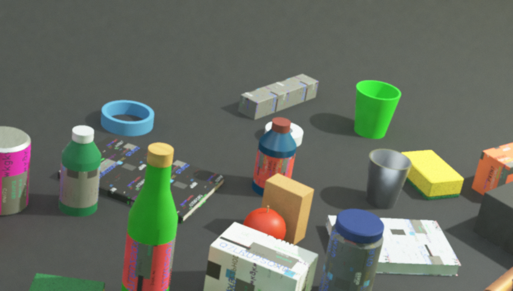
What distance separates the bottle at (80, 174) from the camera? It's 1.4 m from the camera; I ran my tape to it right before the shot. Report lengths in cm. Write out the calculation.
Depth = 140.0 cm, as given
There's nothing to calculate: the depth is 140.0 cm.
